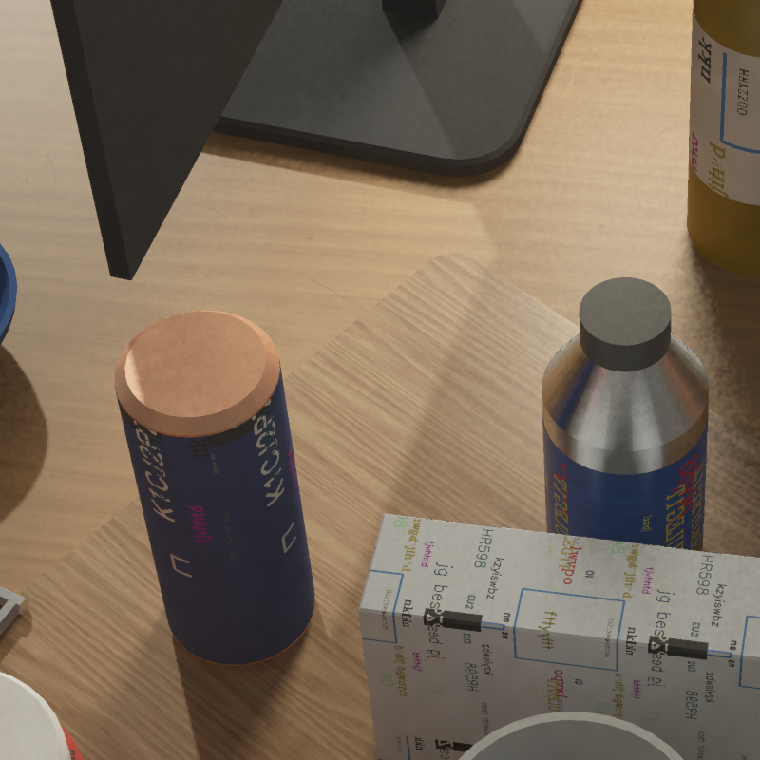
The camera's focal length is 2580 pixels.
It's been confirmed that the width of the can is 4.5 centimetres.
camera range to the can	71.9 centimetres
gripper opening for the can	4.5 centimetres
